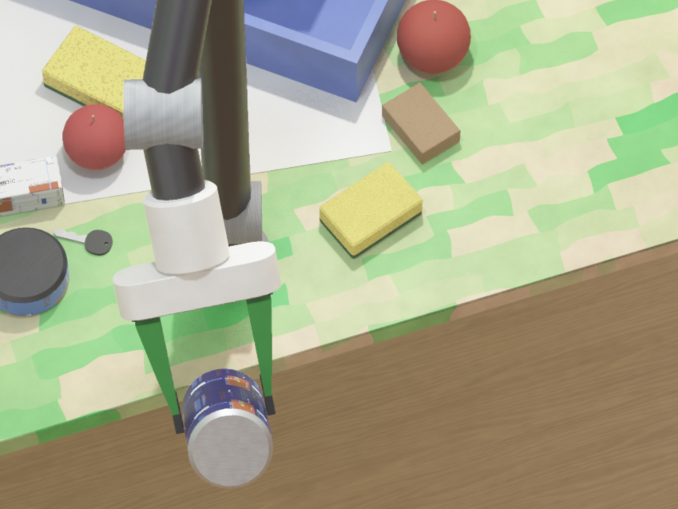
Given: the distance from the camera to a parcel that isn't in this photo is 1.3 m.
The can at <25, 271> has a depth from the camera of 3.28 m.
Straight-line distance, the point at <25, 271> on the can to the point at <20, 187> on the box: 0.09 m.
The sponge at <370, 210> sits 3.32 m from the camera.
